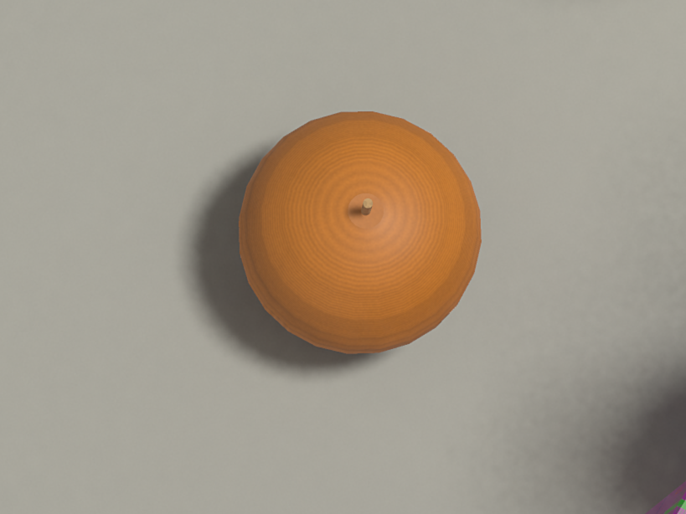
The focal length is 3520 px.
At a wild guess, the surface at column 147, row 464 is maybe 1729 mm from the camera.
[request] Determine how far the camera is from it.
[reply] 951 mm.
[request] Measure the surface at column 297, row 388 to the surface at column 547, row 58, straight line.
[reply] 116 mm.
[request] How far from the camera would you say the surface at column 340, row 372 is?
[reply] 958 mm.
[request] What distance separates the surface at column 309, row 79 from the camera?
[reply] 972 mm.
